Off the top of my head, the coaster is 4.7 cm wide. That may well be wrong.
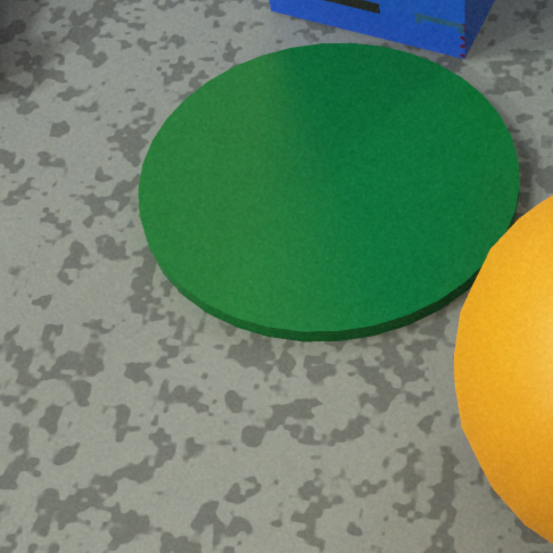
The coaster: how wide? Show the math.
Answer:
Distance from the camera ~ 33.5 cm
Edge pixels: (138, 192), (519, 192)
Size in the image = 519 - 138 = 381 px
Focal length ~ 1390 px
True size = distance from the camera * size in the image / focal length = 33.5 * 381 / 1390 = 9.2 cm
